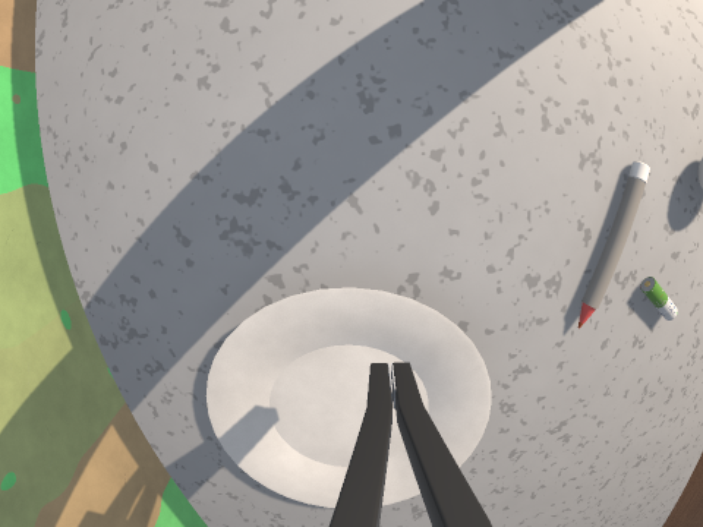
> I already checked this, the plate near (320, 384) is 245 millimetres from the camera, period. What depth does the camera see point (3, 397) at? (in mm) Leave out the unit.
214
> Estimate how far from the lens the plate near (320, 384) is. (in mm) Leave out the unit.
245
